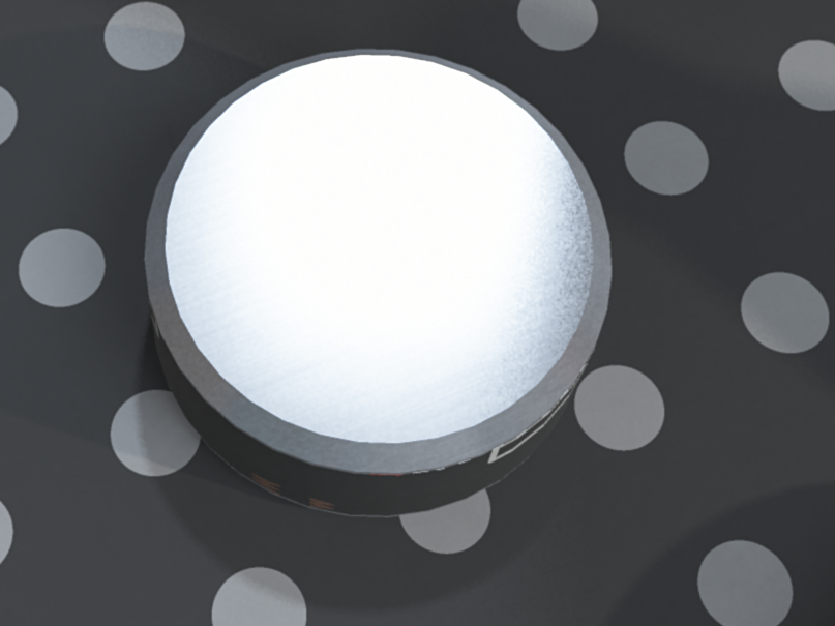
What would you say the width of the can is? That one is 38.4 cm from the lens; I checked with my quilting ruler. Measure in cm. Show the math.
Distance ≈ 38.4 cm (given)
Endpoints: (151, 310), (610, 253)
Span in pixels = √((610 − 151)² + (310 − 253)²) = 463 px
Focal length ≈ 1700 px
Physical span = distance × span in pixels ÷ focal length = 38.4 × 463 ÷ 1700 = 10.5 cm
